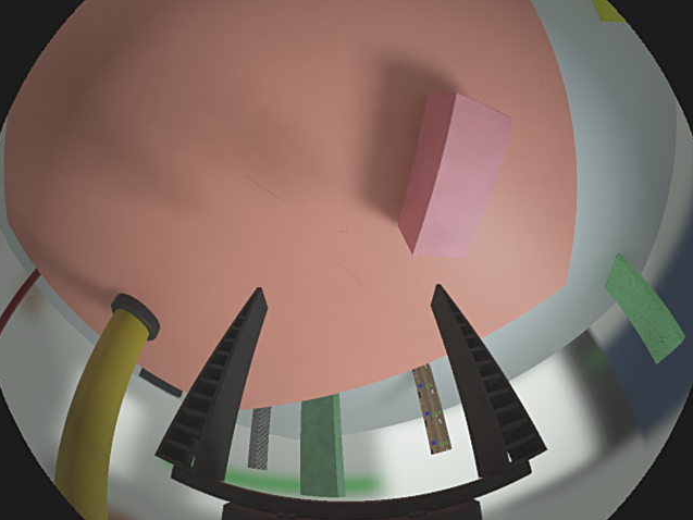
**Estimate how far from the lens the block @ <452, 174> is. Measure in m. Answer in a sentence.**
Its depth is about 0.118m.

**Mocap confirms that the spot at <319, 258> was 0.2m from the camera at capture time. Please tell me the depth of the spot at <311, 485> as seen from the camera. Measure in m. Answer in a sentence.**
It's 0.903m away.

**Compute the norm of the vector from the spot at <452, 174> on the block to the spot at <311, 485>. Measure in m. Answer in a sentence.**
I get 1.653m.

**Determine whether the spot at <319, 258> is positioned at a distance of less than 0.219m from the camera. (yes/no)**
Yes

